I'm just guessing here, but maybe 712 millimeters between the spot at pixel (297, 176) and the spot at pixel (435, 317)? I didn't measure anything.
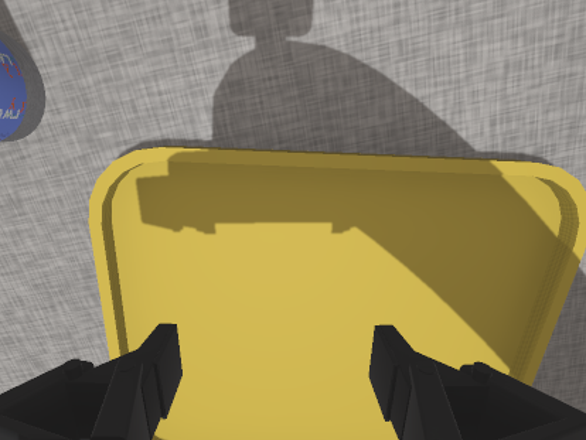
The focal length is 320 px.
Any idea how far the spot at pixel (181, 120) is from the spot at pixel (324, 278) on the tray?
131 millimeters
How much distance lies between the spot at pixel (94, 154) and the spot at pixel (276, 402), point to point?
216 millimeters
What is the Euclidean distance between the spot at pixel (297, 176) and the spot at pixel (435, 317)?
138 millimeters
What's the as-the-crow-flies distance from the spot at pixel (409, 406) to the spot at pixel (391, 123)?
151 millimeters
